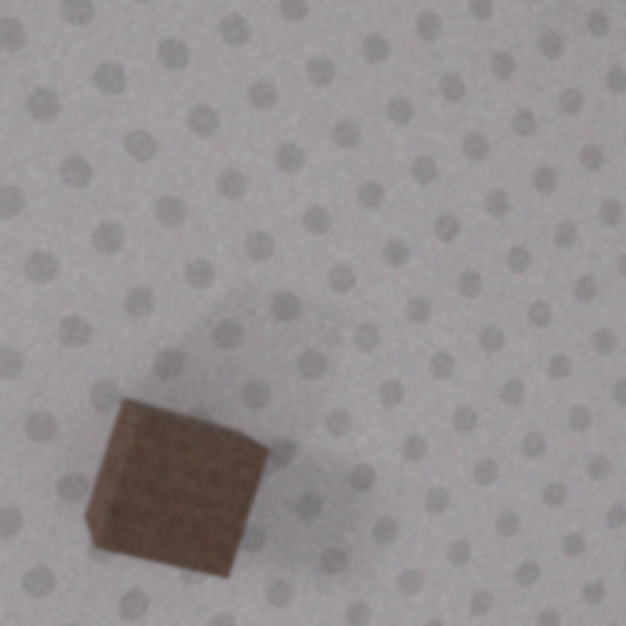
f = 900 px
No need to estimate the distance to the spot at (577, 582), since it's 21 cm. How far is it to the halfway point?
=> Going by the figure you gave, it's 10.5 cm.
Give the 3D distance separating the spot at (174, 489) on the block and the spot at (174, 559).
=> I get 1.2 cm.
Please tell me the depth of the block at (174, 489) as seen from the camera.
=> It's 15.5 cm away.
